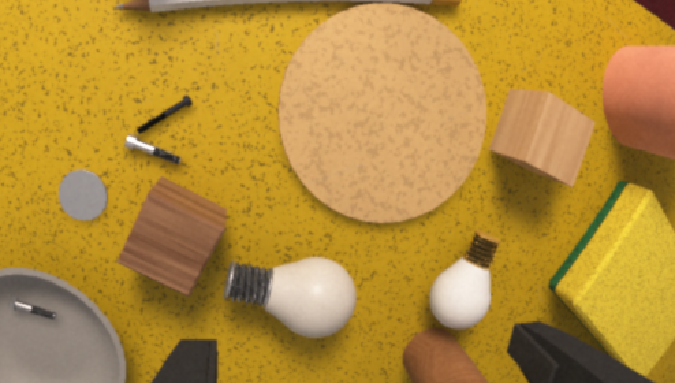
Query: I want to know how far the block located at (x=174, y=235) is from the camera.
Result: 15.5 centimetres.
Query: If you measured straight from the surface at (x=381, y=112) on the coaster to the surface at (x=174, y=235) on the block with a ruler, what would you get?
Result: 9.6 centimetres.
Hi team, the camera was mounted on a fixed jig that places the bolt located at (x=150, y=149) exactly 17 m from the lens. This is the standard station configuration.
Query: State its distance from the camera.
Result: It looks closer to 17 centimetres, so I'd double-check that 17 m.
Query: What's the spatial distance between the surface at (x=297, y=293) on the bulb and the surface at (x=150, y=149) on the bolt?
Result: 8.1 centimetres.
